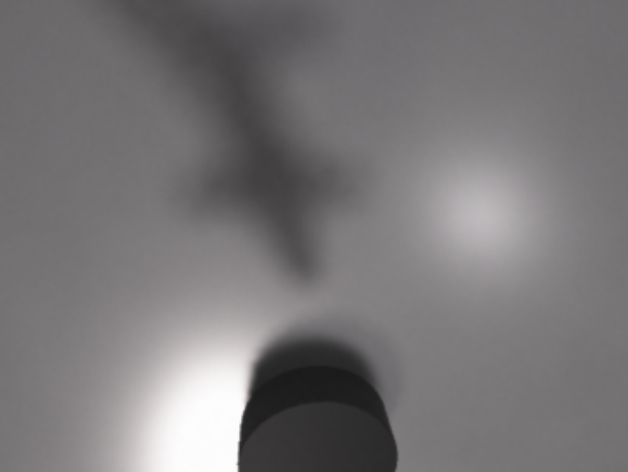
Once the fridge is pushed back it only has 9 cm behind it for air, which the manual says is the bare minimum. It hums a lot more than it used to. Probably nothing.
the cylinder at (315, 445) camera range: 18 cm
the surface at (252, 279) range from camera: 19 cm
